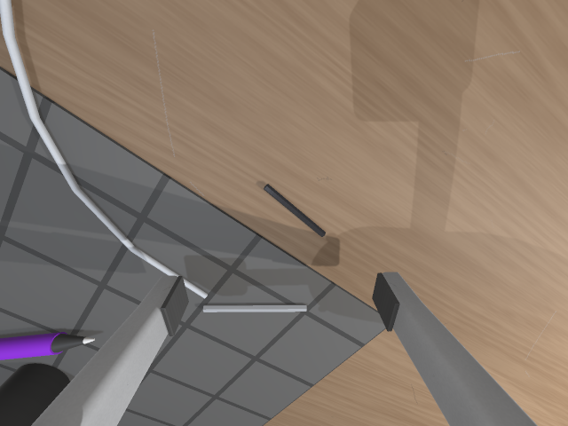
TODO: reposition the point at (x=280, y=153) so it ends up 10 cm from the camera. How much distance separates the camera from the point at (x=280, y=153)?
Around 11.8 cm.
